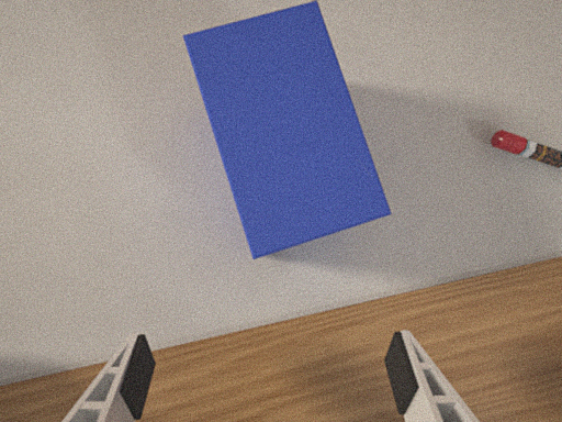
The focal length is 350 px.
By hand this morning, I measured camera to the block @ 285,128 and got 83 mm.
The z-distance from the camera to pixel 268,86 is 84 mm.
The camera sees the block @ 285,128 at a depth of 83 mm.
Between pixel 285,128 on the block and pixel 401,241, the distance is 64 mm.
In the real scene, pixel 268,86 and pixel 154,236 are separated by 64 mm, point to point.
